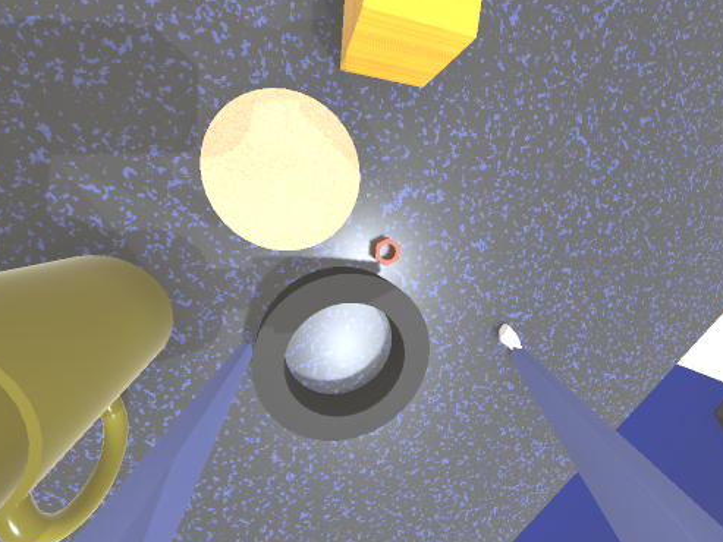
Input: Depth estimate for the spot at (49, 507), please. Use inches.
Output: around 6.7 inches
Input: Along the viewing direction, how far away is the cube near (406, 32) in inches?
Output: around 5.1 inches
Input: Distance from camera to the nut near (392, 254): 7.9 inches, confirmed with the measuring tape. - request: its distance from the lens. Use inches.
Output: 7.9 inches
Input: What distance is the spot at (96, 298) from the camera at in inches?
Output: around 4.7 inches
